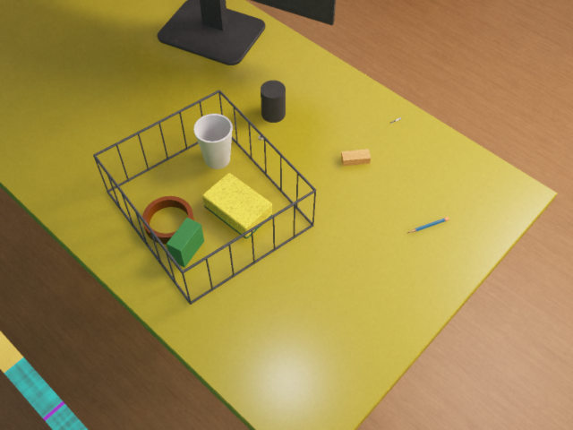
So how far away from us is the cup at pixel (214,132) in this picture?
129.7 centimetres
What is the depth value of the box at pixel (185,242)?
114.1 centimetres
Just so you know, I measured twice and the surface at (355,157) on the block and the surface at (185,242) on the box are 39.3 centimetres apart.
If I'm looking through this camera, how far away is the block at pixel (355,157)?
130.3 centimetres
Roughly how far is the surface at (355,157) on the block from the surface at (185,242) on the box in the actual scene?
39.3 centimetres
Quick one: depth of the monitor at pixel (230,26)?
153.8 centimetres
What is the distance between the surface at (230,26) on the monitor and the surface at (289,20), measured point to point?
113.4 centimetres
